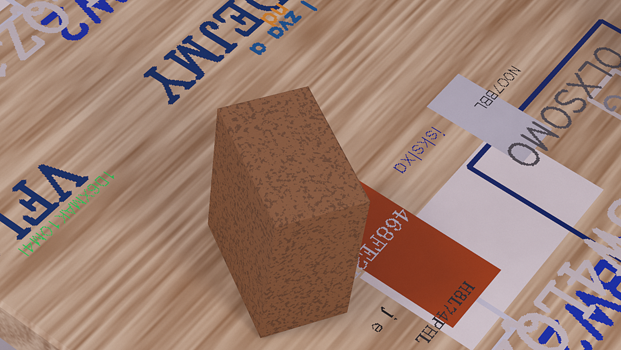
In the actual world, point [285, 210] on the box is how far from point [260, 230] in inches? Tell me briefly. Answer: Straight-line distance, point [285, 210] on the box to point [260, 230]: 0.8 in.
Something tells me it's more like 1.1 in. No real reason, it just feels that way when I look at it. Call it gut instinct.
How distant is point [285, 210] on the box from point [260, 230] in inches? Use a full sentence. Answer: Going straight from point [285, 210] on the box to point [260, 230] covers 0.8 in.
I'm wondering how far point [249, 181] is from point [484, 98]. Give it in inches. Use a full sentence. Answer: The vector from point [484, 98] to point [249, 181] has a length of 7.4 in.
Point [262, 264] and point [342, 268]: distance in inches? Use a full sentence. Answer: As the crow flies, point [262, 264] to point [342, 268] is 1.4 in.
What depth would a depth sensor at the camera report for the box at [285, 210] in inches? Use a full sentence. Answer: The box at [285, 210] is at a depth of 25.6 in.
